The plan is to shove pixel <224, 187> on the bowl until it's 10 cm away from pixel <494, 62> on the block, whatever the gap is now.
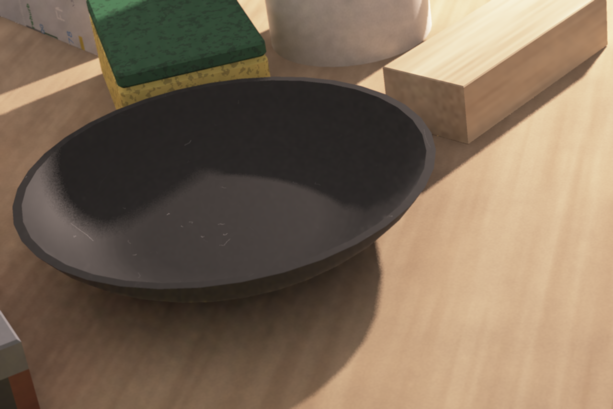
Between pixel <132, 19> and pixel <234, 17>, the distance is 4 cm.
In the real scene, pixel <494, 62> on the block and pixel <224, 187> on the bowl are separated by 11 cm, point to point.
